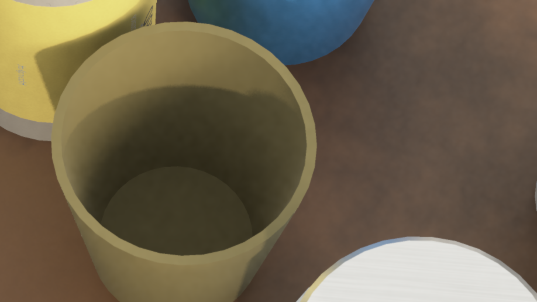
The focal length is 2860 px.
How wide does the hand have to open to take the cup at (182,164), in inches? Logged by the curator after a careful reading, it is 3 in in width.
3 in
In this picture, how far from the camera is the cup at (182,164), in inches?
35.5 in
